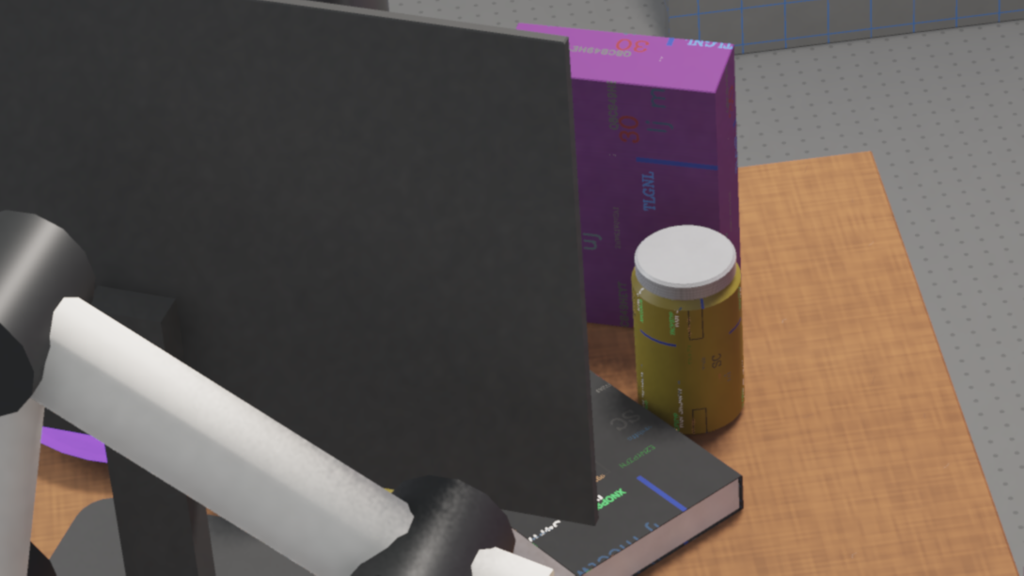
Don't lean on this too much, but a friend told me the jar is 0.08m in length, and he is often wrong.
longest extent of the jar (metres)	0.15
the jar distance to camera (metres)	2.67
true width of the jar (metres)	0.08
